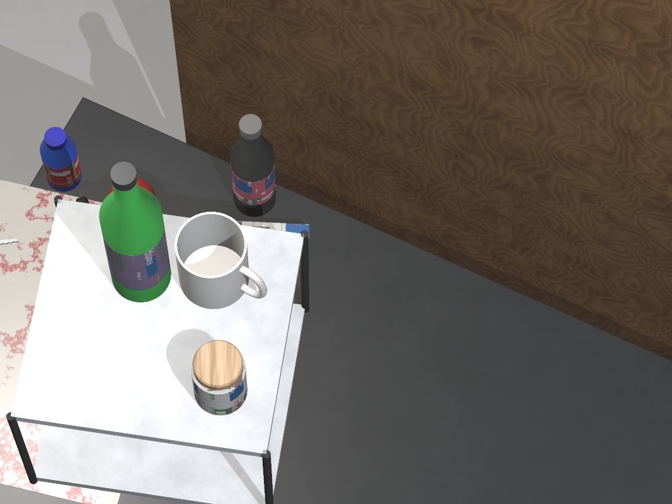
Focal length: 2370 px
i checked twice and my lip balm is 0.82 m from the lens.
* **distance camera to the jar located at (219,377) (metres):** 2.85
